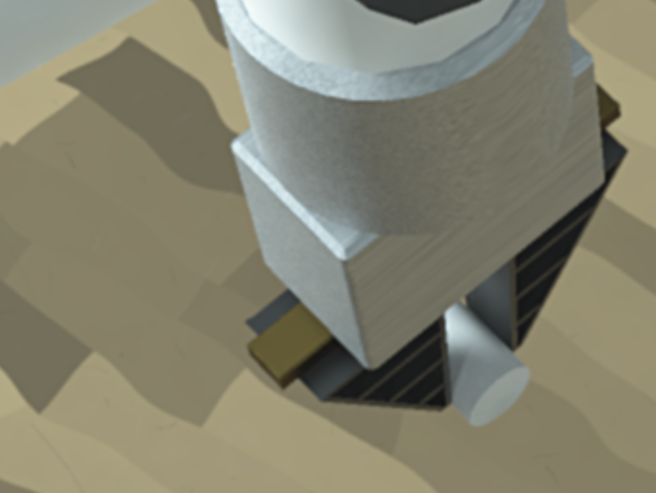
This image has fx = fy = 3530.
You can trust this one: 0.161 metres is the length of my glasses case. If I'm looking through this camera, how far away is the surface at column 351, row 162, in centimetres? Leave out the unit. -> 63.3
